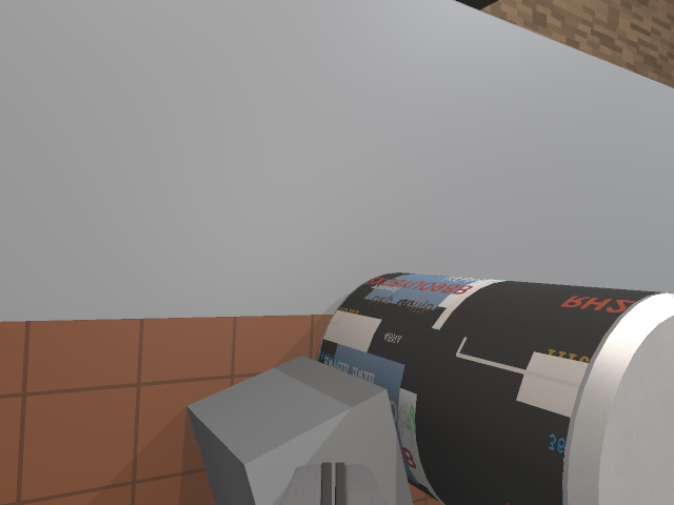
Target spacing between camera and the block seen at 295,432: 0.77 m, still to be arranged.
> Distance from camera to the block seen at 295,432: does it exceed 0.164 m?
No.
